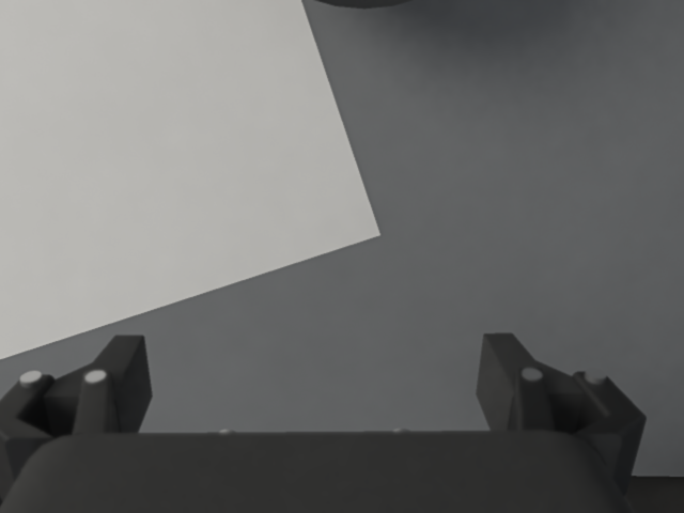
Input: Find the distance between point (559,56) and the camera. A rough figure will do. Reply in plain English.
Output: The z-distance from the camera to point (559,56) is 29 cm.
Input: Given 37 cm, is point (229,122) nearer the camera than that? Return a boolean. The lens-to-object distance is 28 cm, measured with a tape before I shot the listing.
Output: True
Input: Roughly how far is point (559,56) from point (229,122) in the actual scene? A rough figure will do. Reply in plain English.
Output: Taking depth into account, point (559,56) and point (229,122) are 15 cm apart.
